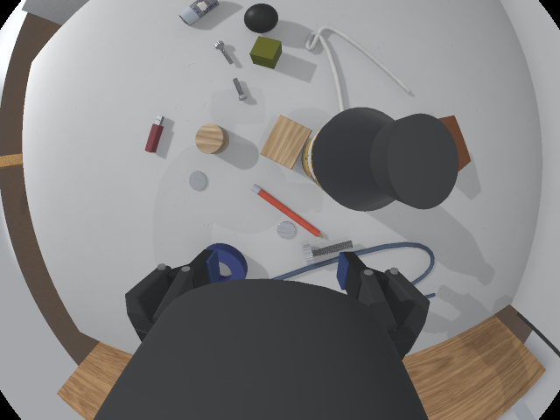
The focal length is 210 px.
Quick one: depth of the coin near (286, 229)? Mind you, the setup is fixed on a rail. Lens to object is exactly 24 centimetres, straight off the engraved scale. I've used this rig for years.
It's 24 centimetres away.
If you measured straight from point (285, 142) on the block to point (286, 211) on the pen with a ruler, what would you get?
8 centimetres
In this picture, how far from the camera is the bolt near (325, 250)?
Depth: 23 centimetres.
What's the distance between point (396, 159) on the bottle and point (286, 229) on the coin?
Straight line: 19 centimetres.
